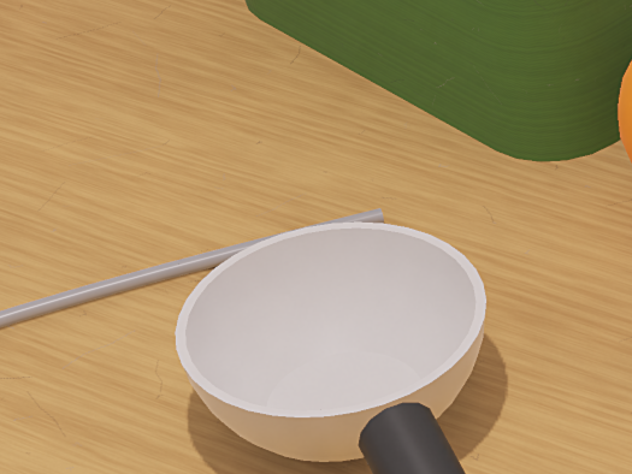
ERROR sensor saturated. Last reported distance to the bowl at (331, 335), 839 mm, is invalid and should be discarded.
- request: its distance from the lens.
approx. 1030 mm
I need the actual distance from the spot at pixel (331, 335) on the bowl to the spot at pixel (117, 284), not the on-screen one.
approx. 81 mm
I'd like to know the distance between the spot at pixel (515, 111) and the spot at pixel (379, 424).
approx. 227 mm
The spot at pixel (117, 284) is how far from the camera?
approx. 1072 mm
